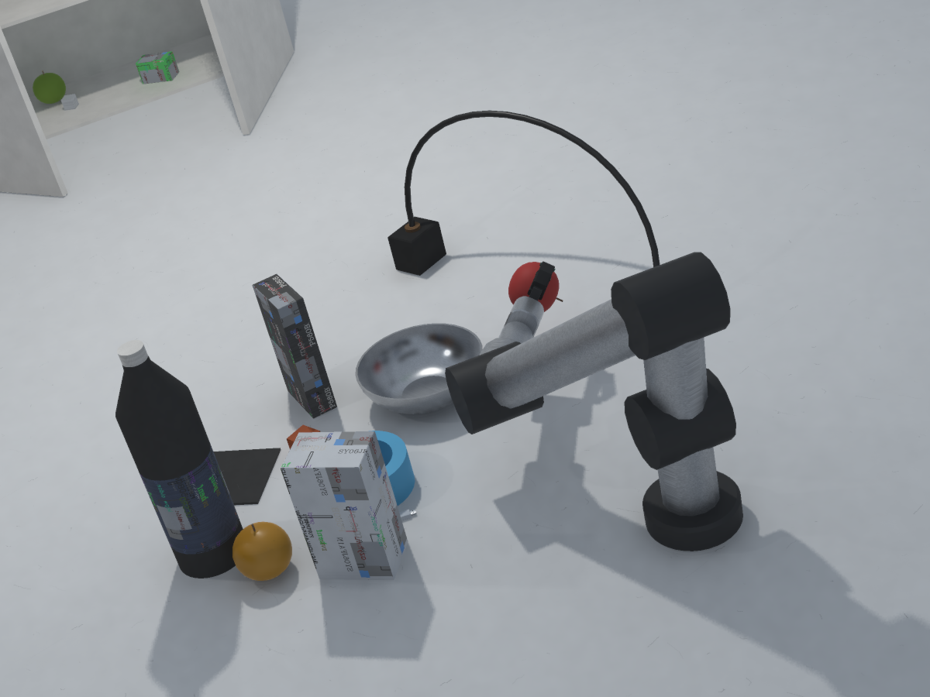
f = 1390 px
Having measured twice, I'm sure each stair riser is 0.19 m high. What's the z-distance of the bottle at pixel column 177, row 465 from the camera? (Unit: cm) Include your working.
Physical span ≈ 8.5 cm
Edges: (139, 472), (209, 443)
Span in the image = √((209 − 139)² + (472 − 443)²) = 76 px
Depth = focal length × physical span ÷ span in the image = 1390 × 8.5 ÷ 76 = 155.5 cm
